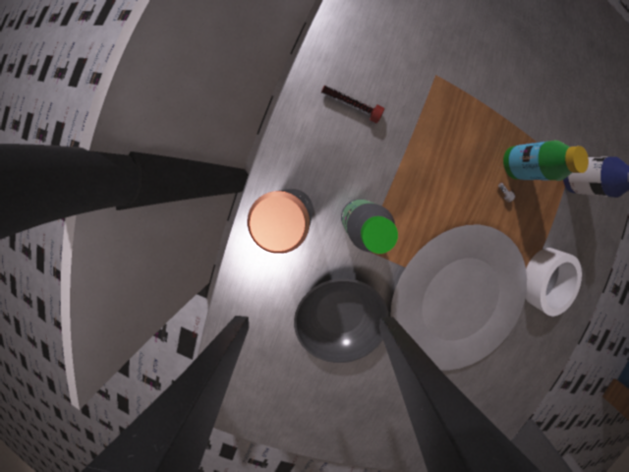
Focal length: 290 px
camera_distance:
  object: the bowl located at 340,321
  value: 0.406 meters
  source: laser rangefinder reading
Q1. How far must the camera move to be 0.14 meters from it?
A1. 0.266 meters

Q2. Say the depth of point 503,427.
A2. about 0.457 meters

